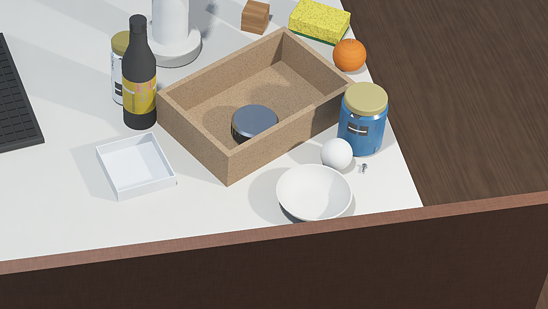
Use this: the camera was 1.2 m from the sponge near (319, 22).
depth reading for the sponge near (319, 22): 1.2 m
